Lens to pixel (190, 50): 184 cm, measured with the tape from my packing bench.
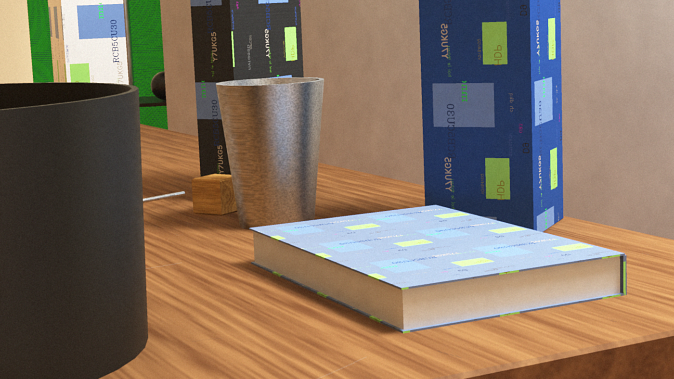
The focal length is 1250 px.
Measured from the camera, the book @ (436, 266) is 50 cm away.
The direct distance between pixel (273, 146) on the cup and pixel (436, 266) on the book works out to 20 cm.
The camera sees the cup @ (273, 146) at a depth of 67 cm.
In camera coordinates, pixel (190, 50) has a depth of 184 cm.
